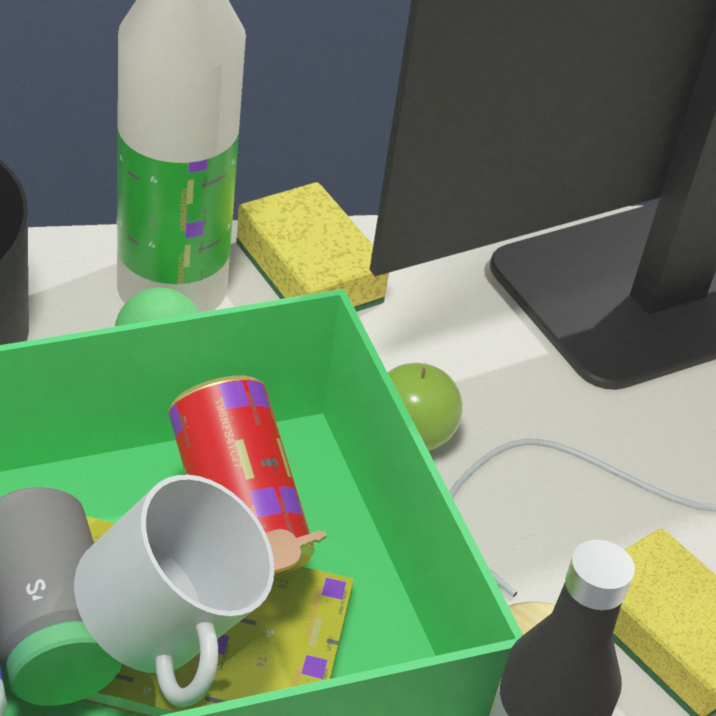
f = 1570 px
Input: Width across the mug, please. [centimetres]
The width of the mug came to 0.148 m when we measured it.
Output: 14.8 cm
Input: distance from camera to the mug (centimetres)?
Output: 121.6 cm
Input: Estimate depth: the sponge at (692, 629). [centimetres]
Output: 124.3 cm
